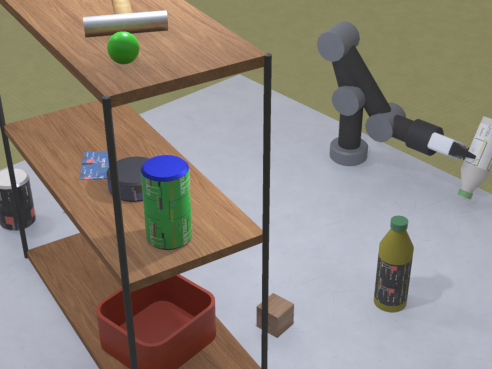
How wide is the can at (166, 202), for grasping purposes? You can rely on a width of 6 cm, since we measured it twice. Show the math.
True span = 6.0 cm (your figure)
So the width is 6.0 cm.
